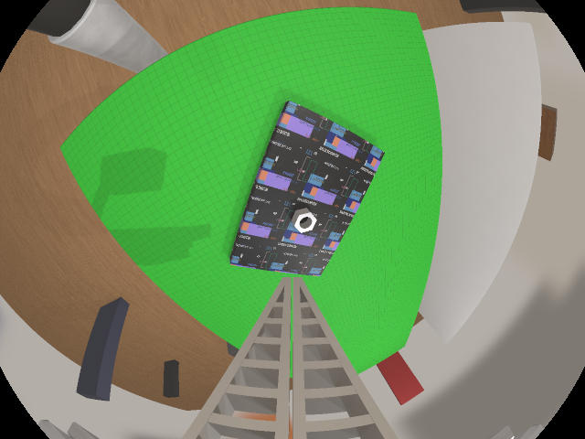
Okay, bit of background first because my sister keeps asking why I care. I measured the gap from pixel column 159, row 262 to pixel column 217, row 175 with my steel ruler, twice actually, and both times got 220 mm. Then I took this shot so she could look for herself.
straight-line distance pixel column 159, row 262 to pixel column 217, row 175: 220 mm
